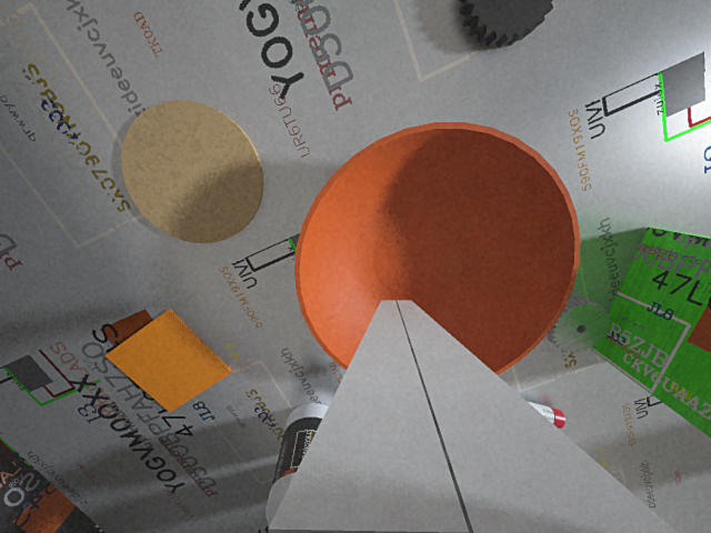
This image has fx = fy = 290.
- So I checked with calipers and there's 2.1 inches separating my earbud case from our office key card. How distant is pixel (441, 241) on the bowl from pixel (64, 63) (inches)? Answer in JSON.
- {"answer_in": 10.2}
